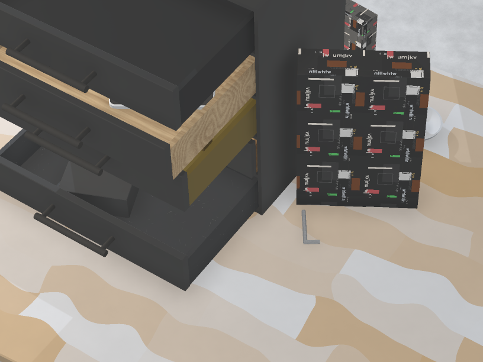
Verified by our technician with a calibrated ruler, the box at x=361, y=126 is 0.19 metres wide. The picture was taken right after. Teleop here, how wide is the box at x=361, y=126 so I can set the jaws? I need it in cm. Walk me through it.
Real size ≈ 19.0 cm, as given
No estimate is needed, so the answer is 19.0 cm.
